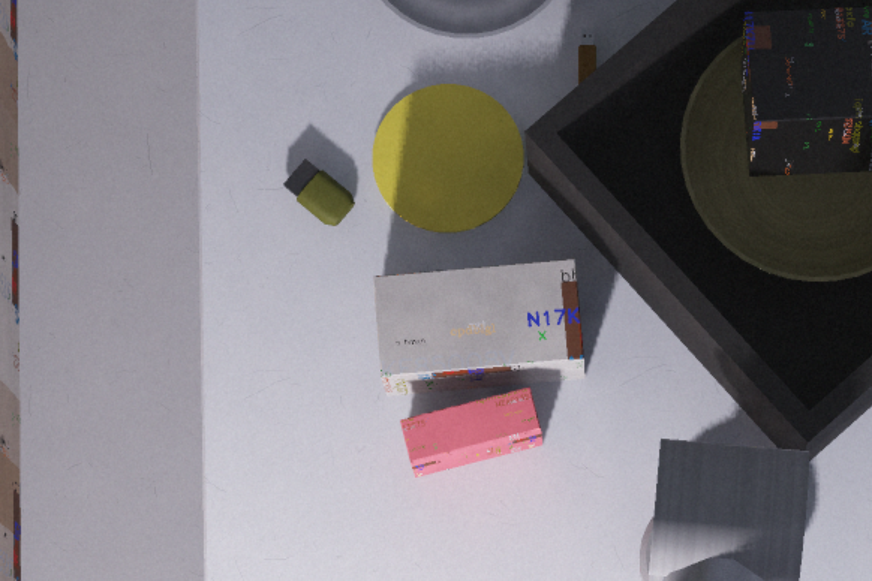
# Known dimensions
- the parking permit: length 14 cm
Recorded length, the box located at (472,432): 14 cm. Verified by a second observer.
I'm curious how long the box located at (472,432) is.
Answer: 14 cm
